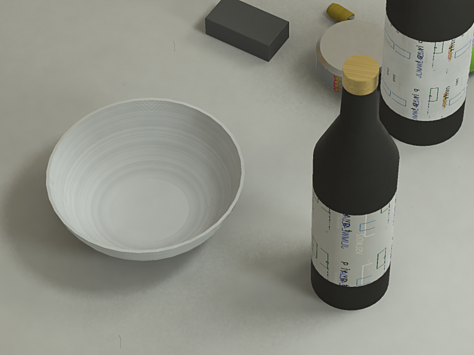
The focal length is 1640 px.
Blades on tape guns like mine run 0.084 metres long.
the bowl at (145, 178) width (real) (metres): 0.19
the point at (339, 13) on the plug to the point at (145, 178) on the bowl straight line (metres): 0.3
